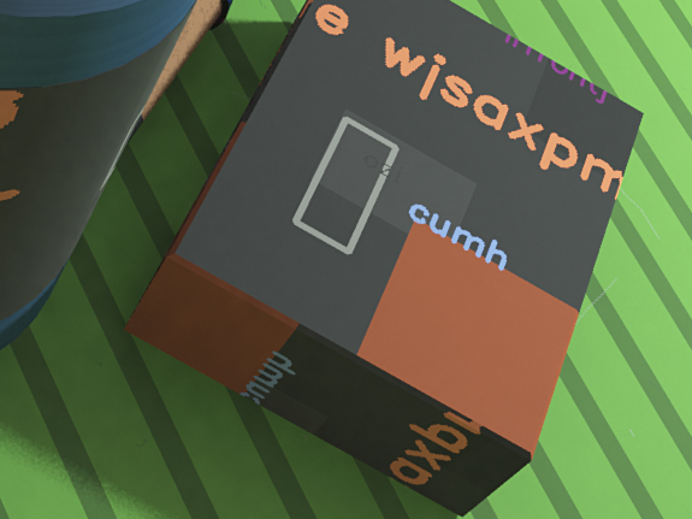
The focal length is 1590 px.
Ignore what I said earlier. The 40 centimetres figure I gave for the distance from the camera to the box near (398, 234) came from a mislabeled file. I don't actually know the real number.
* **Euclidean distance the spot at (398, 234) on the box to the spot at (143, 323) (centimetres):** 4.5
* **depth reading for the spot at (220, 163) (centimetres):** 26
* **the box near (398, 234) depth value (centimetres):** 26.6
